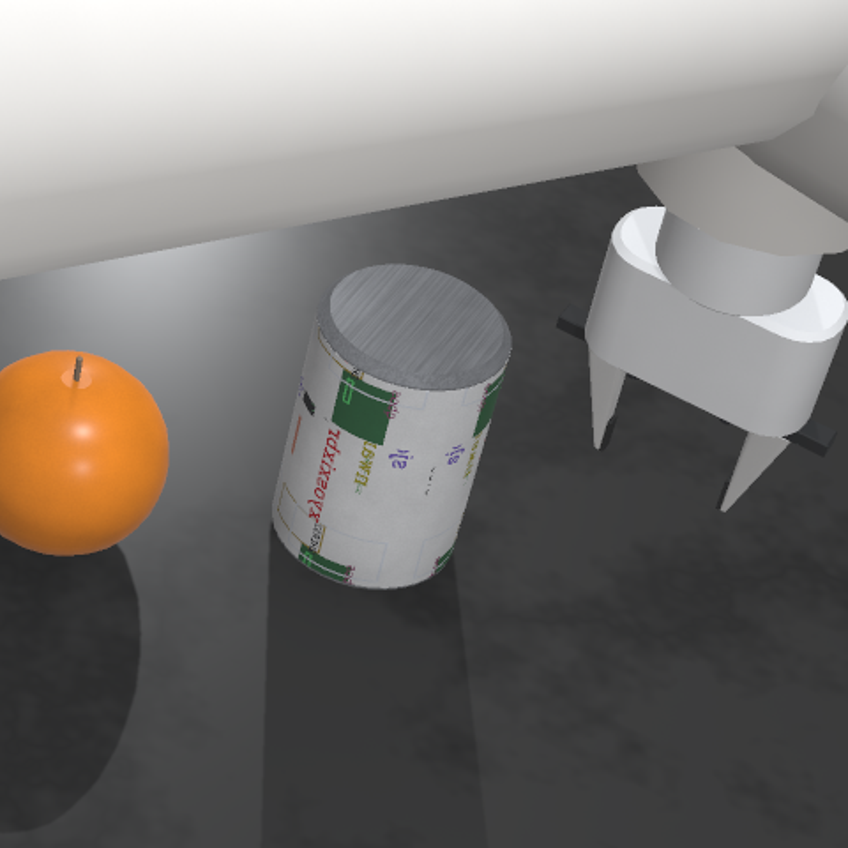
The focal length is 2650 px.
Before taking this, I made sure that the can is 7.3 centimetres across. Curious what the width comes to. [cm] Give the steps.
Physical size = 7.3 cm (as stated)
There's nothing to calculate: the width is 7.3 cm.
